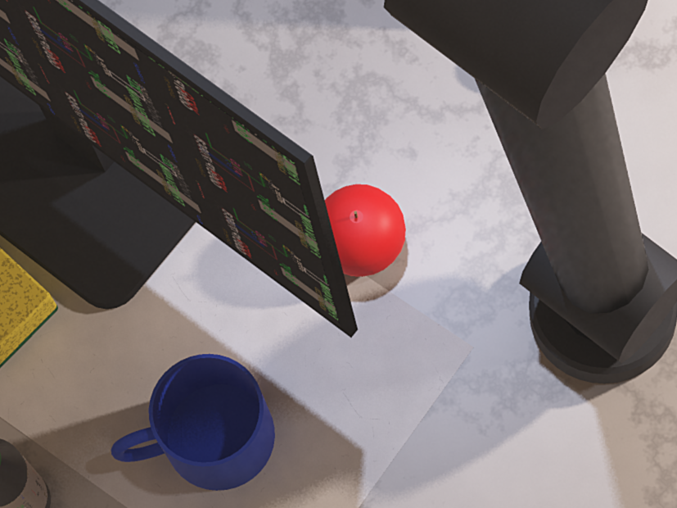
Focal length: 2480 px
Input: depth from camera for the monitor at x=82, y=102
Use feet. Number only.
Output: 5.7
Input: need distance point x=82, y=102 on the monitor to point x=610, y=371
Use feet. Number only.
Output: 1.5
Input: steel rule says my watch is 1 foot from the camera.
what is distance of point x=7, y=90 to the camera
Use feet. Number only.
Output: 6.6
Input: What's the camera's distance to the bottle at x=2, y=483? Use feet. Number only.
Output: 5.9
